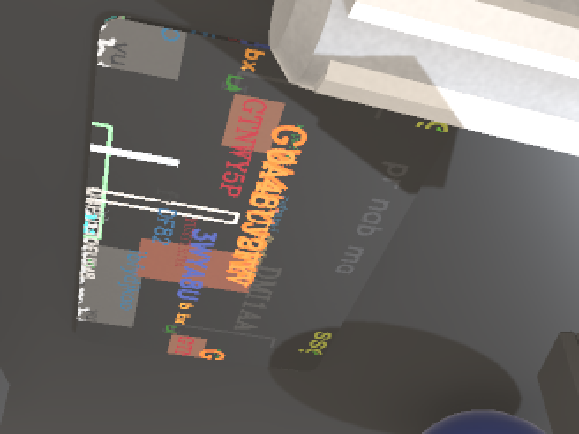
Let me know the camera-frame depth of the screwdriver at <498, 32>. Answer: 7.8 cm, roughly.
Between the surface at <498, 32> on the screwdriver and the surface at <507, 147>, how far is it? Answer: Around 4.5 cm.
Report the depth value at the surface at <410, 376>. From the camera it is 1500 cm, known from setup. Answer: 1500 cm can't be right. It looks like about 17.7 cm.
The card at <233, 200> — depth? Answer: 12.9 cm from the camera.
